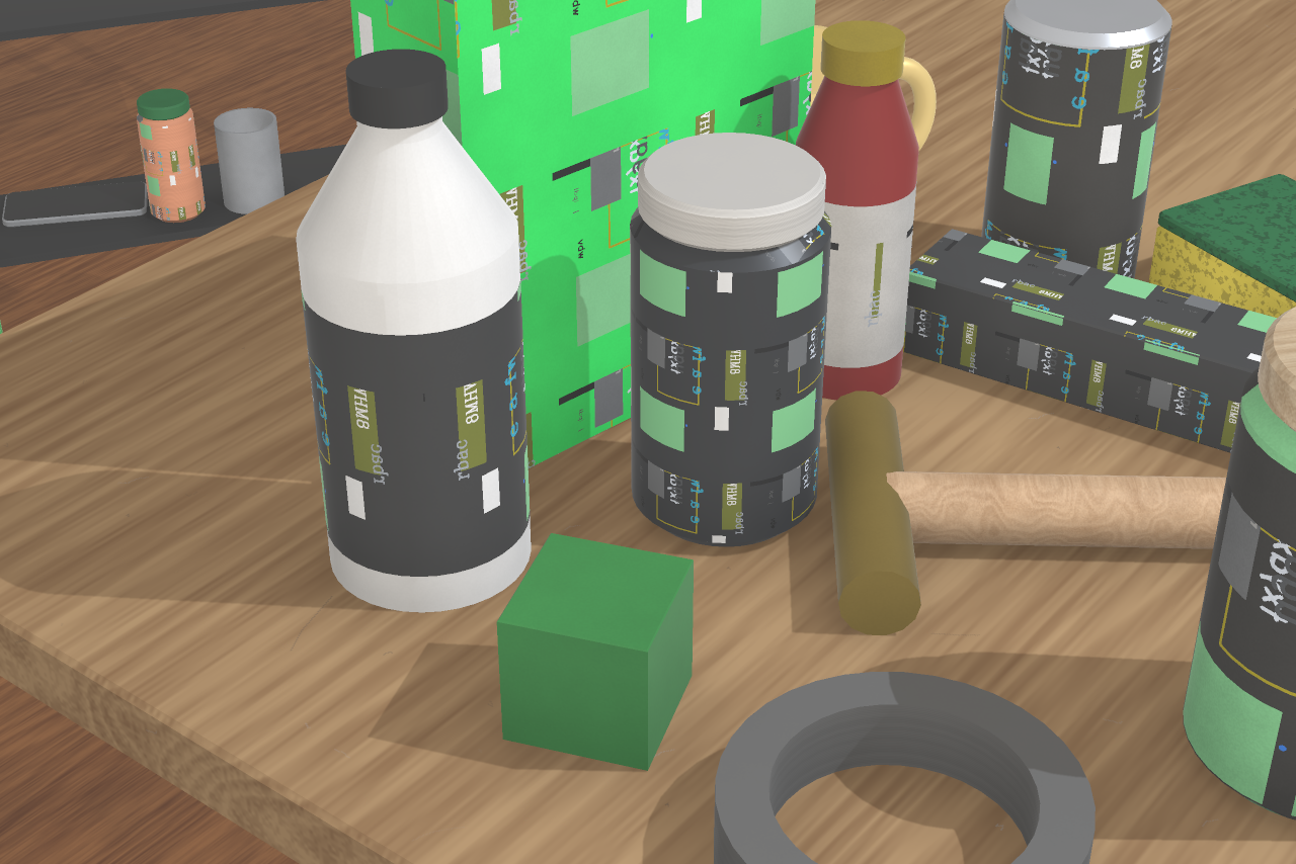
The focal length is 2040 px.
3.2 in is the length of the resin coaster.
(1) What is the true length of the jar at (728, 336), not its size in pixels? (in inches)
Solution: 5.6 in.
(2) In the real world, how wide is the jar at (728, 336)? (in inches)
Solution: 2.5 in.
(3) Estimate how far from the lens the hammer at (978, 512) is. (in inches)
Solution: 27.4 in.
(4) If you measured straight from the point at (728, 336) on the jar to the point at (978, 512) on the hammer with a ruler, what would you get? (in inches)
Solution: 4.4 in.
